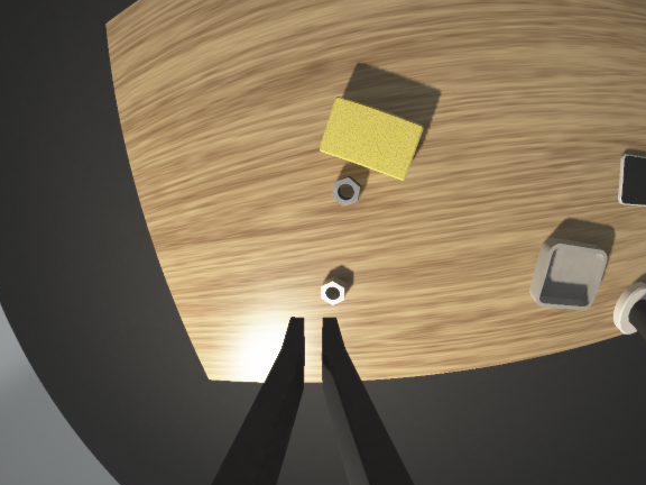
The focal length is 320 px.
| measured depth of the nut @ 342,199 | 39.4 cm. |
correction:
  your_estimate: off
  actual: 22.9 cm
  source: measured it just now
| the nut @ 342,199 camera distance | 22.9 cm. |
